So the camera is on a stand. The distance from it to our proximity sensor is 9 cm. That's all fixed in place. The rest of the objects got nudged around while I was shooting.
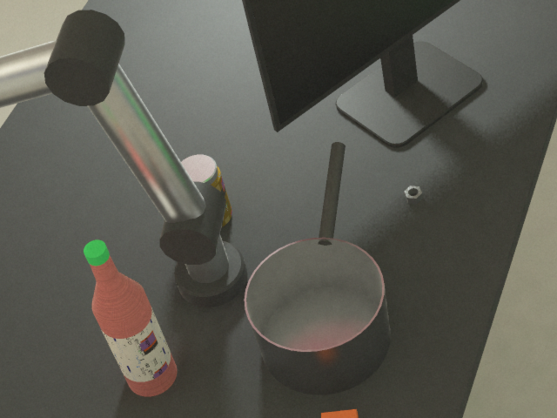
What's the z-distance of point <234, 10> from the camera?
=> 231 cm.
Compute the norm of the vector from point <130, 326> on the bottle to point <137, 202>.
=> 43 cm.
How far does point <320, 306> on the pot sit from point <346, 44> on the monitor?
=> 42 cm.
